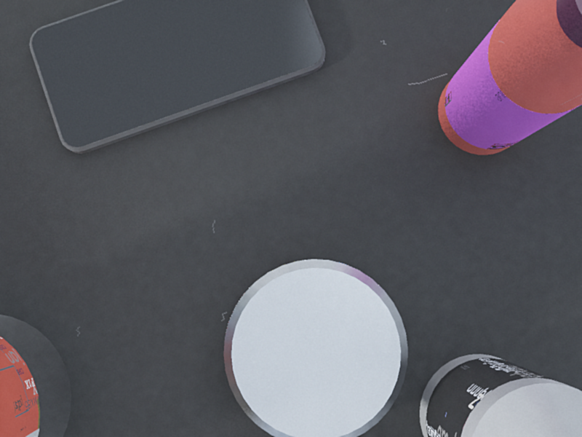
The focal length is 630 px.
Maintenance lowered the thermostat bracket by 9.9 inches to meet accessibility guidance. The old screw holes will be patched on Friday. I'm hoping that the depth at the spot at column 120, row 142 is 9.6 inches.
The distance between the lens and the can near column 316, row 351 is 11.2 inches.
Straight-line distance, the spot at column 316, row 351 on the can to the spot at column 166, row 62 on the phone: 6.5 inches.
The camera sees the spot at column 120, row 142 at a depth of 13 inches.
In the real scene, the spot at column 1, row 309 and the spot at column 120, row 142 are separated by 4.1 inches, point to point.
